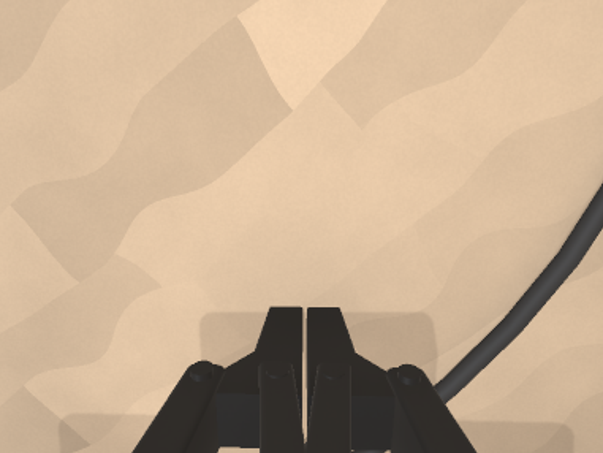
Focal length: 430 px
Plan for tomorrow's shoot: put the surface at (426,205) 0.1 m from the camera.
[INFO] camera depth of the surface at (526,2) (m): 0.1
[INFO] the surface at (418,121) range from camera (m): 0.11
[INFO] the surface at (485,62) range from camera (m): 0.105
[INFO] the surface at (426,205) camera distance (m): 0.118
